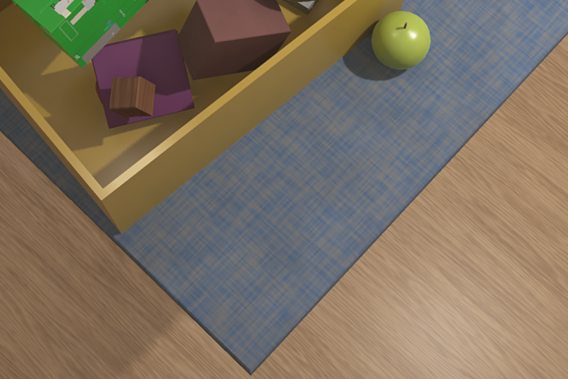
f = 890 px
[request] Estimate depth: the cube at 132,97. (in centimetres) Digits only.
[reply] 88.5
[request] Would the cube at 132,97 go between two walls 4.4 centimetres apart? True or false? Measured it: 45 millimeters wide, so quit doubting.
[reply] false
